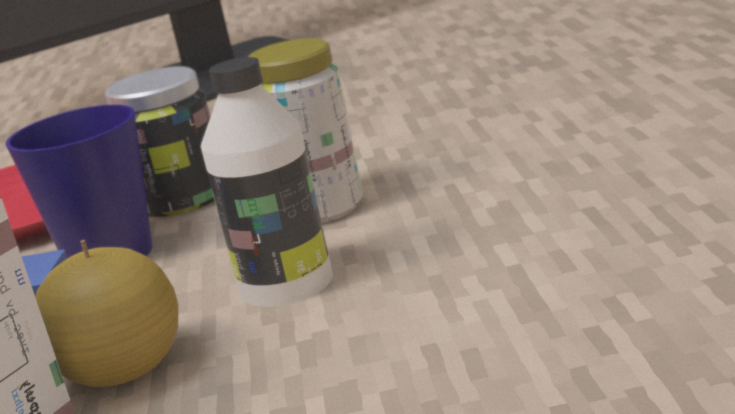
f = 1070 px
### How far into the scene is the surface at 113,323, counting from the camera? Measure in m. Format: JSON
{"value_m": 0.575}

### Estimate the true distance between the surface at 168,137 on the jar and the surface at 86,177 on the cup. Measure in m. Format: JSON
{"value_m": 0.104}

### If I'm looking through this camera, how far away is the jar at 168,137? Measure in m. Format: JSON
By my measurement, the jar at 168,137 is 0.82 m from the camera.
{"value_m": 0.82}

